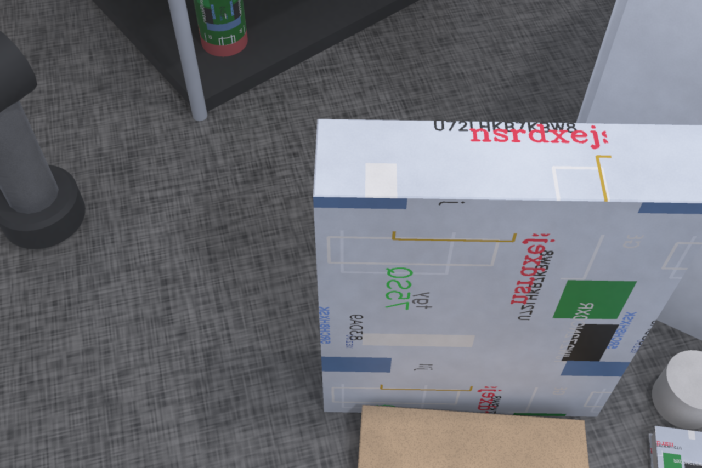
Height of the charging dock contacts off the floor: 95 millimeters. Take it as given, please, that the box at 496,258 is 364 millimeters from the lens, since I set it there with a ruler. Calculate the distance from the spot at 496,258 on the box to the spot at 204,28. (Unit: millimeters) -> 375 millimeters
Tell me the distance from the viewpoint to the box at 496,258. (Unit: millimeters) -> 364 millimeters
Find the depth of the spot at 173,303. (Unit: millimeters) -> 546 millimeters
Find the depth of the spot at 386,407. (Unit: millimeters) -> 480 millimeters
